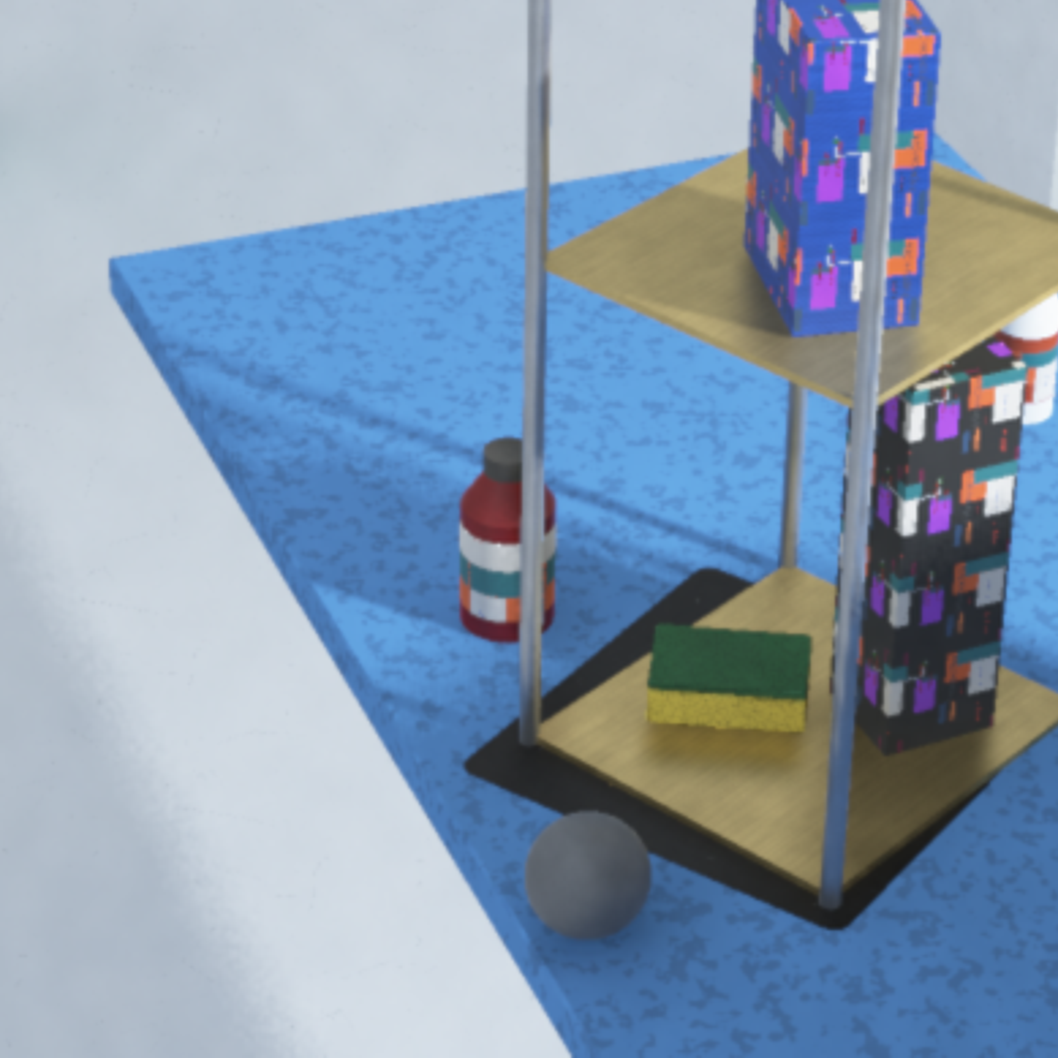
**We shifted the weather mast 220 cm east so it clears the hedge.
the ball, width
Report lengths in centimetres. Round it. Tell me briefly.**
Roughly 6 cm.

